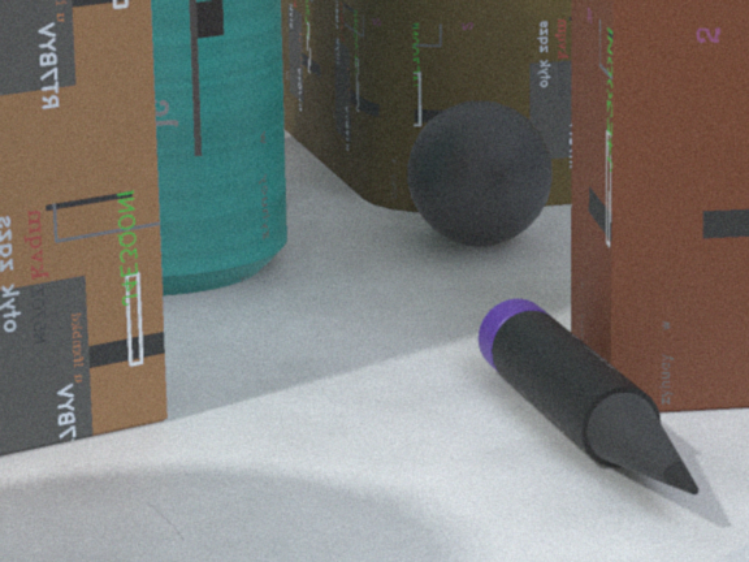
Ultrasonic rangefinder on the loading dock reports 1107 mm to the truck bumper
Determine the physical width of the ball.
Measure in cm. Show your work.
Depth: about 69.0 cm
Opposite edges: (408, 173), (551, 173)
Size in the image = 551 - 408 = 143 px
Focal length: about 3020 px
Real size = depth * size in the image / focal length = 69.0 * 143 / 3020 = 3.3 cm
